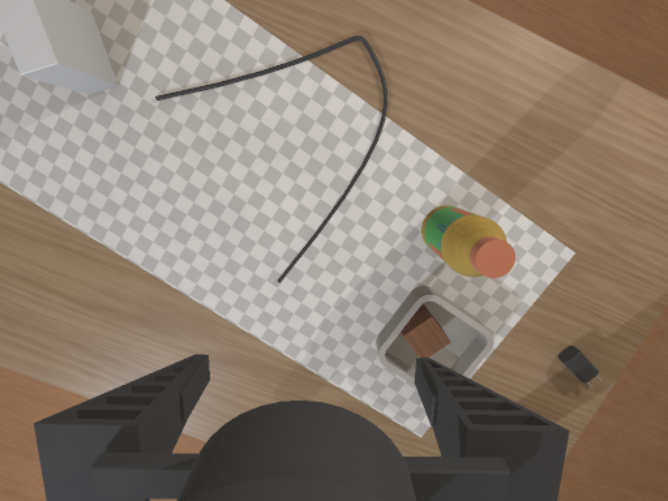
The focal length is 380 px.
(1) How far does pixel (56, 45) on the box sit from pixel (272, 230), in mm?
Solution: 240 millimetres
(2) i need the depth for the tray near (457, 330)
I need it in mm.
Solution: 441 millimetres
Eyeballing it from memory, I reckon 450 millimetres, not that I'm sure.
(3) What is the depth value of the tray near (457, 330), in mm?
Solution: 441 millimetres
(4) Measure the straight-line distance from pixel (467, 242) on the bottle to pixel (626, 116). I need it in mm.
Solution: 250 millimetres
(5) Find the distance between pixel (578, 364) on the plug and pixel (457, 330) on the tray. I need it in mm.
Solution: 139 millimetres
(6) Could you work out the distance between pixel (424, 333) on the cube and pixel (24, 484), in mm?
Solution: 1536 millimetres
